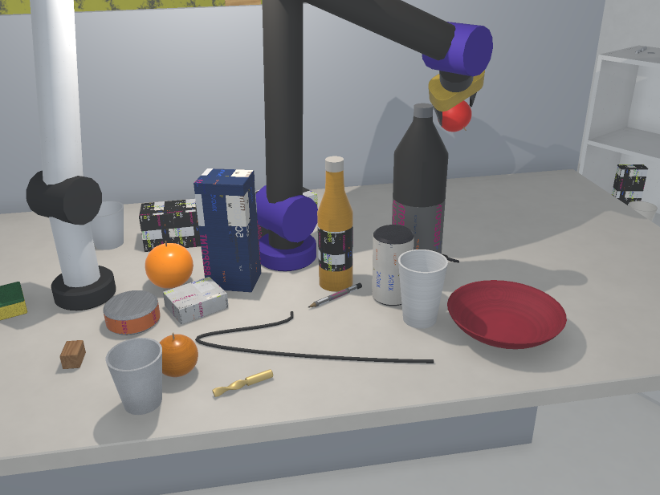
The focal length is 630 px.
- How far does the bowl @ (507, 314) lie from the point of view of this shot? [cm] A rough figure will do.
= 101
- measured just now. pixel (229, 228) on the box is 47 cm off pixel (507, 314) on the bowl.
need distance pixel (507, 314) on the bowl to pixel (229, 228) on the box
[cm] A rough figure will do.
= 47
